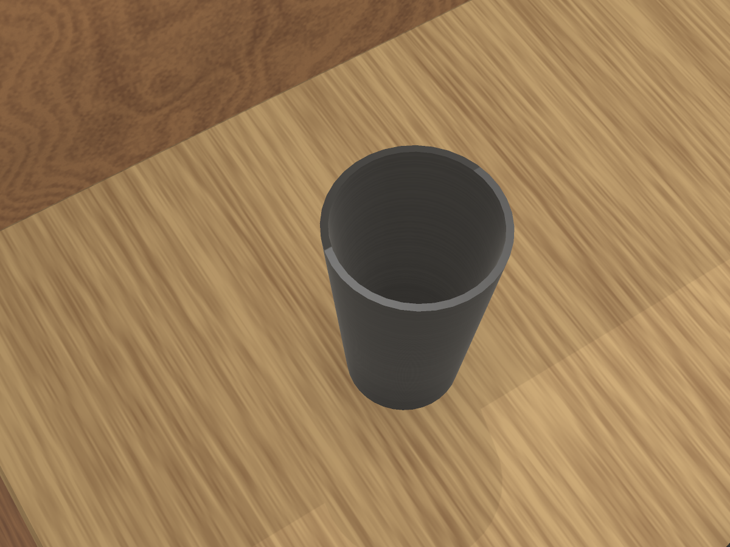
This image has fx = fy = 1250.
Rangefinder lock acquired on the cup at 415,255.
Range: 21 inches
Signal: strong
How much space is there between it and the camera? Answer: 21 inches.
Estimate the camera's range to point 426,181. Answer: 19 inches.
